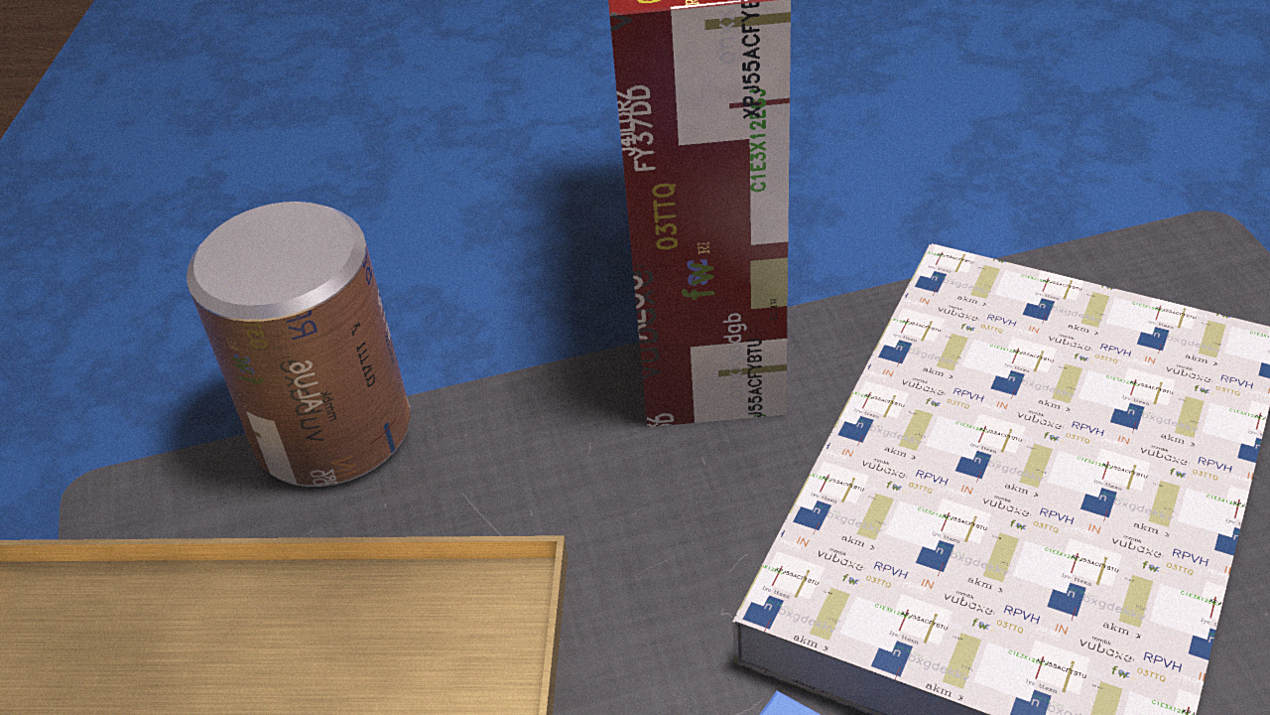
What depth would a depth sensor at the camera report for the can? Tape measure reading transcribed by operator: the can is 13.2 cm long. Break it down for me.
True span = 13.2 cm, as given
Edge pixels: (255, 208), (360, 475)
Span in pixels = √((360 - 255)² + (475 - 208)²) = 287 px
Focal length ≈ 1380 px
Depth = focal length · true span / span in pixels = 1380 · 13.2 / 287 = 63.5 cm
